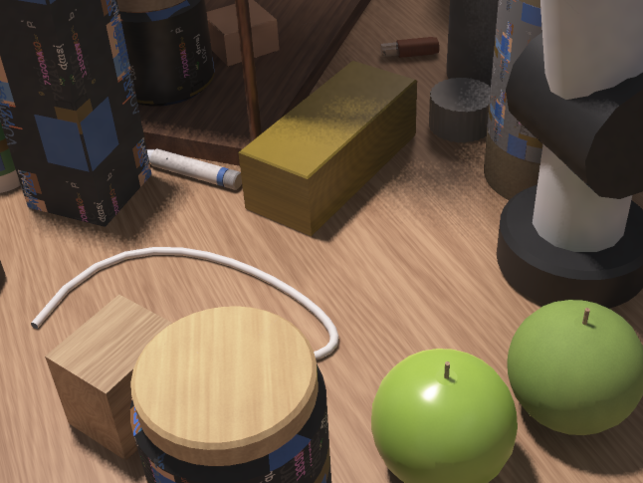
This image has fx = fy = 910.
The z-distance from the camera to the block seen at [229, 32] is 30.6 inches.
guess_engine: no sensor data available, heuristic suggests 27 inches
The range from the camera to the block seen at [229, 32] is 30.6 inches.
